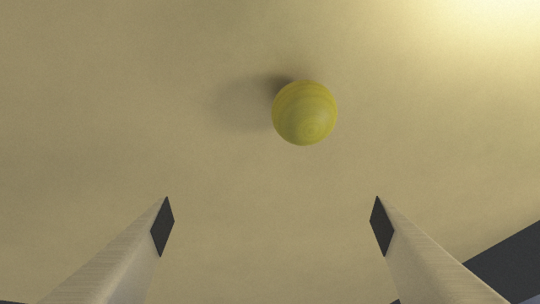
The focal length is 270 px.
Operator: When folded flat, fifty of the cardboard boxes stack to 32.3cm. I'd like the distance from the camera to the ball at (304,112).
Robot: Approx. 14.5cm.
